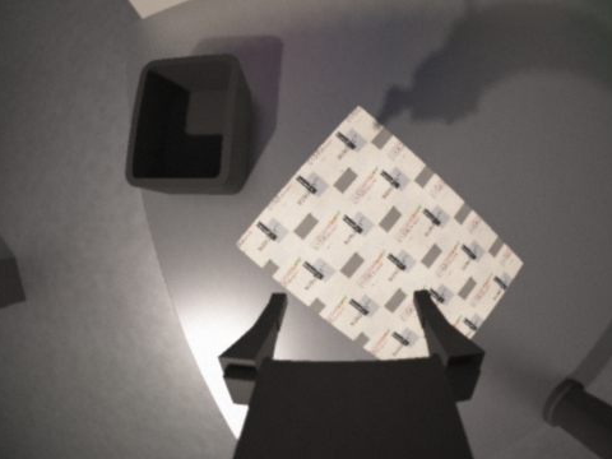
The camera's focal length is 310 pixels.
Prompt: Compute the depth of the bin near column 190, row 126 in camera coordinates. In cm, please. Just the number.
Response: 33.1

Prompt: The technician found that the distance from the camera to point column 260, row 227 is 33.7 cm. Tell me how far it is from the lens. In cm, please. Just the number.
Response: 33.7

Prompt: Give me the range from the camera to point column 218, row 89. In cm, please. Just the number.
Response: 32.9

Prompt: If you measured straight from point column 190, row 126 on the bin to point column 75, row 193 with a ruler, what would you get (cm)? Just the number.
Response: 132.3

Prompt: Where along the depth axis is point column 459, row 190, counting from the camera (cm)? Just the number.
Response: 33.7

